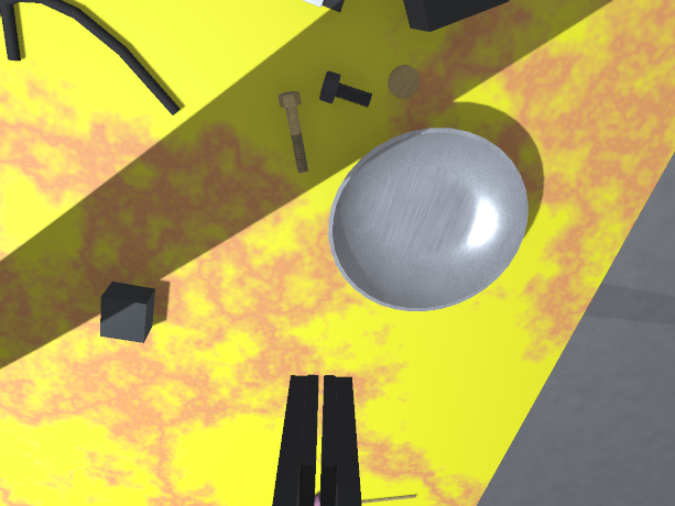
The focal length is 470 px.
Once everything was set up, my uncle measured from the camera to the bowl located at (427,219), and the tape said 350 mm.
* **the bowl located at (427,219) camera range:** 350 mm.
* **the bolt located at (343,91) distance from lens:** 296 mm.
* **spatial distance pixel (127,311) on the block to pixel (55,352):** 98 mm.
